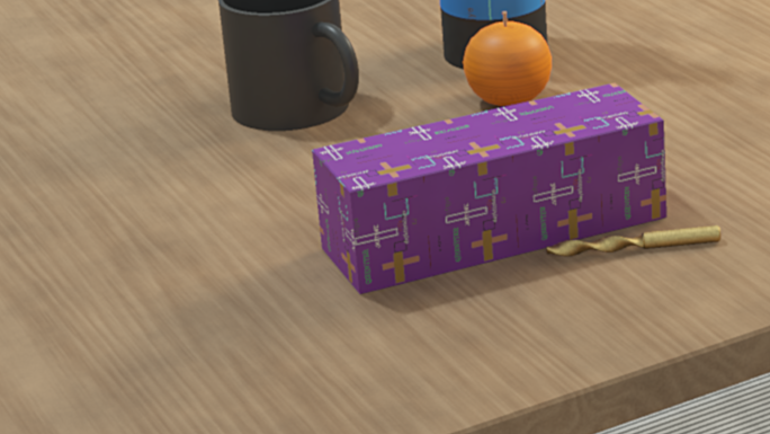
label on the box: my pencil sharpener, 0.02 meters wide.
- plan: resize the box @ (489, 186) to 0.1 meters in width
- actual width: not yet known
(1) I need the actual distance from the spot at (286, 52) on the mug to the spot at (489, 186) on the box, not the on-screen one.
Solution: 0.25 meters
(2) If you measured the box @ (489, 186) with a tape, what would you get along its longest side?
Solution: 0.21 meters
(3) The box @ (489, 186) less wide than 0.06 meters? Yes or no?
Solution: no
